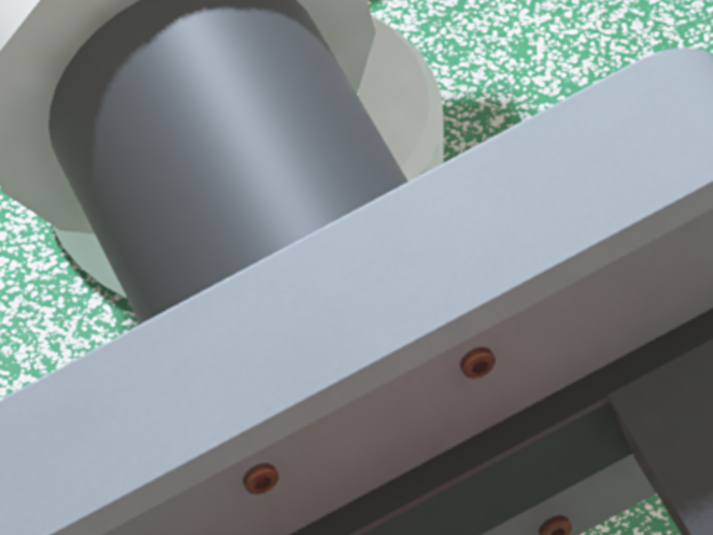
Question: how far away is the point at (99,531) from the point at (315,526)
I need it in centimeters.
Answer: approx. 3.3 cm

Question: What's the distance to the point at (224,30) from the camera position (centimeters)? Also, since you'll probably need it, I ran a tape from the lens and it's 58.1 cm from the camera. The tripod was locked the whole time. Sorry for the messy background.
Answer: 58.1 cm

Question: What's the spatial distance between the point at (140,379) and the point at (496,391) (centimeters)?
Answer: approx. 4.9 cm

